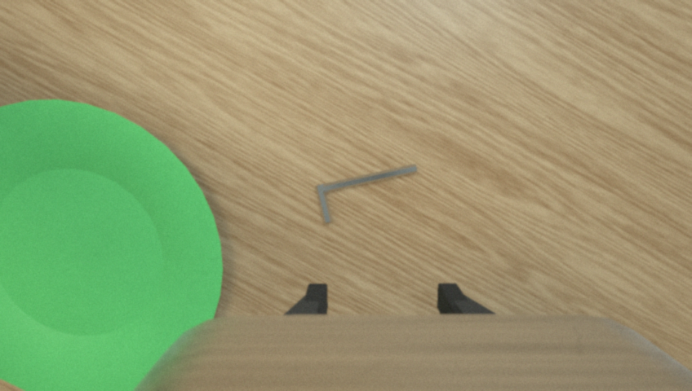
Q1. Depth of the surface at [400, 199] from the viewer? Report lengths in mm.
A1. 301 millimeters

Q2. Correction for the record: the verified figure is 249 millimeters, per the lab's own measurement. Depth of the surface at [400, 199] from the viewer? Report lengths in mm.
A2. 249 millimeters

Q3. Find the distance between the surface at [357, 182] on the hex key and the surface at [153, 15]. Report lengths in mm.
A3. 150 millimeters

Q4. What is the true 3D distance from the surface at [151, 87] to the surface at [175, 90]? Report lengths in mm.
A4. 14 millimeters

